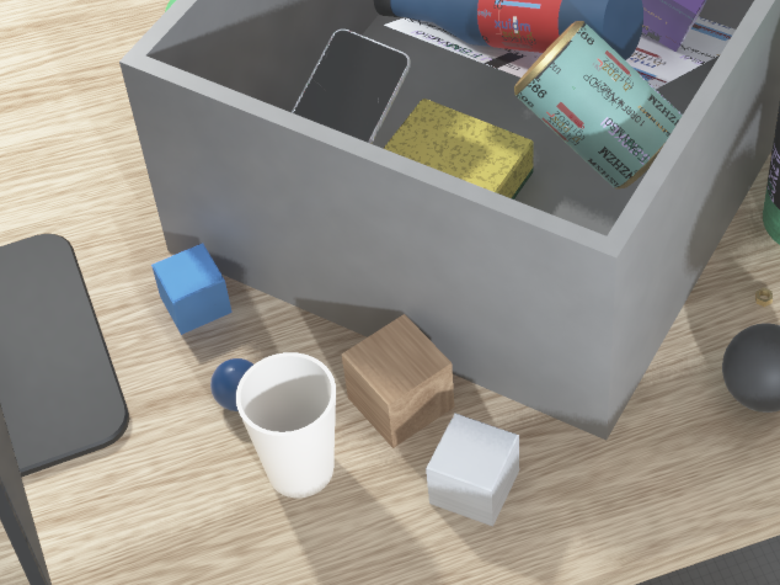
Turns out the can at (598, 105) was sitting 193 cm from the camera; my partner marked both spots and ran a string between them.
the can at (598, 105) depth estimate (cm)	193
